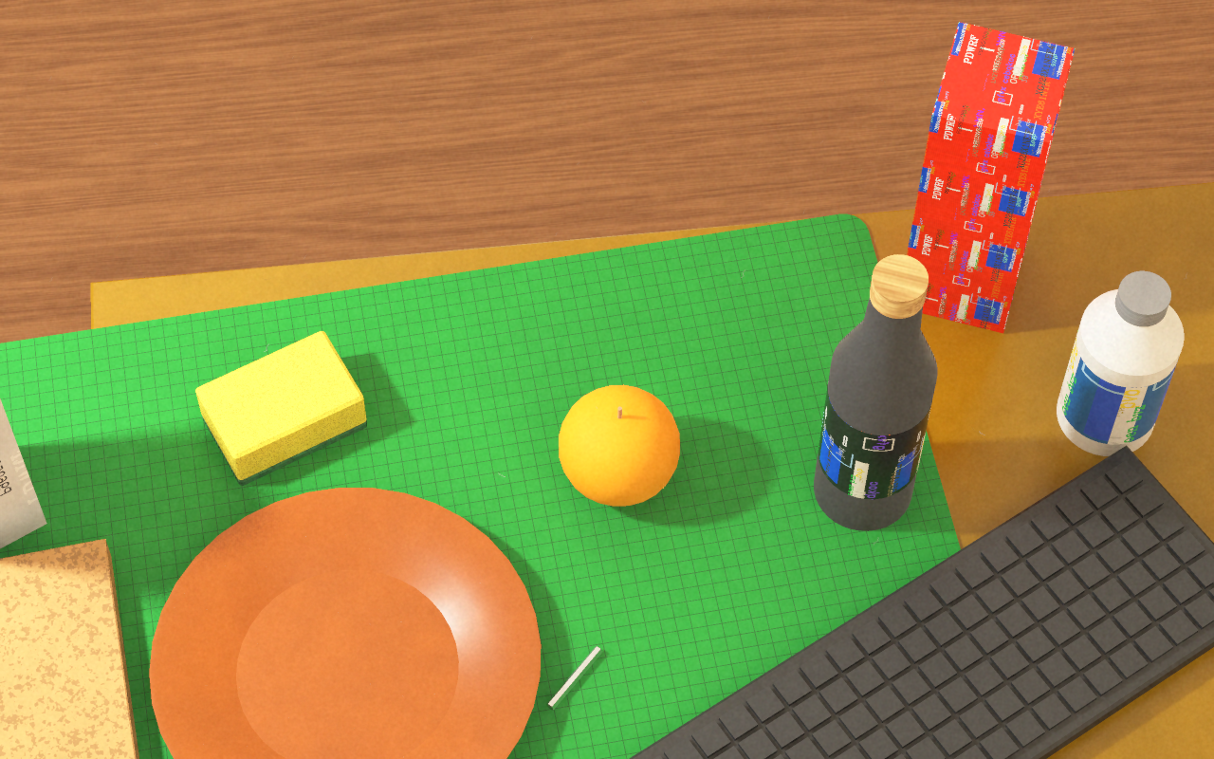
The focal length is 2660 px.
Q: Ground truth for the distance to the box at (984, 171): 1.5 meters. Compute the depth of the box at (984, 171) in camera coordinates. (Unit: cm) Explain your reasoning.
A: Distance = 150.0 cm (given)
There's nothing to calculate: the depth is 150.0 cm.
